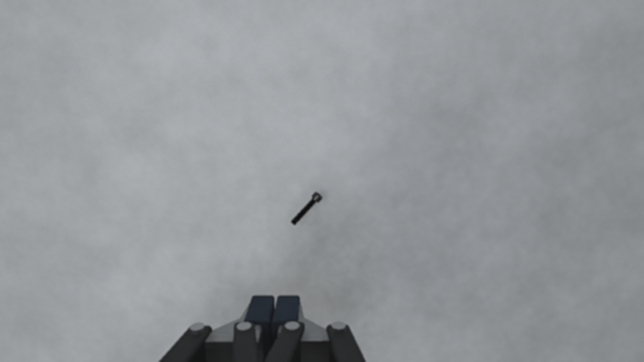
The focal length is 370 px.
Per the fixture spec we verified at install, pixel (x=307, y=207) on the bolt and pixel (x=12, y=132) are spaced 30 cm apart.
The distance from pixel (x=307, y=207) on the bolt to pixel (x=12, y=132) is 30 cm.
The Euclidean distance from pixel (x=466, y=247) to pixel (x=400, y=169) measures 11.2 cm.
